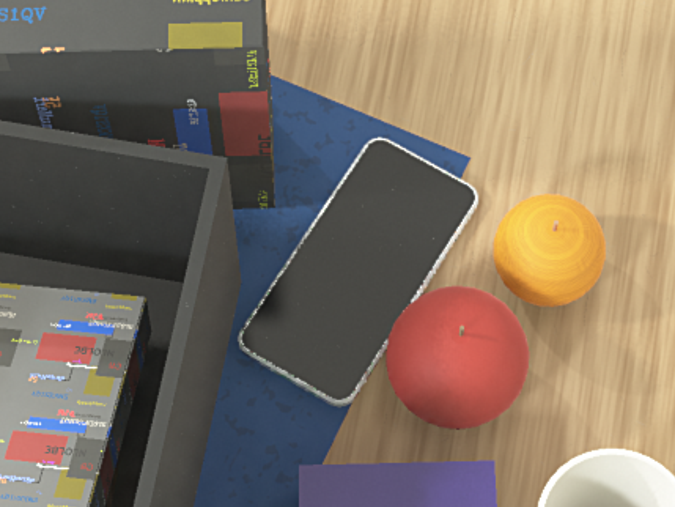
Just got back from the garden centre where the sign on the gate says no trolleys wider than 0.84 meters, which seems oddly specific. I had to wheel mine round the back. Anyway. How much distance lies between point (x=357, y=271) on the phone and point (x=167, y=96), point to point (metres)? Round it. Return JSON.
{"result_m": 0.18}

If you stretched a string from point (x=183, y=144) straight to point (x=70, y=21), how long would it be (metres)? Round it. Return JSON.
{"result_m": 0.12}

